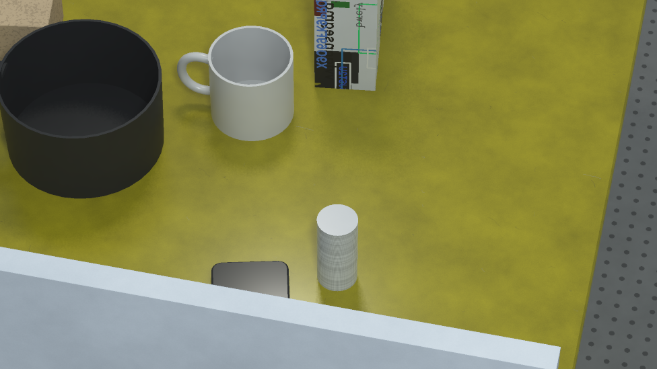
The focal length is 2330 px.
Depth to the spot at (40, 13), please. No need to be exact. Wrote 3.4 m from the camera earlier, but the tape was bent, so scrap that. 2.5 m.
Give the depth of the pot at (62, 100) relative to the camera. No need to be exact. 2.5 m.
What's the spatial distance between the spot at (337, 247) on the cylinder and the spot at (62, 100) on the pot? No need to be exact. 0.4 m.
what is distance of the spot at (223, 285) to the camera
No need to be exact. 2.3 m.
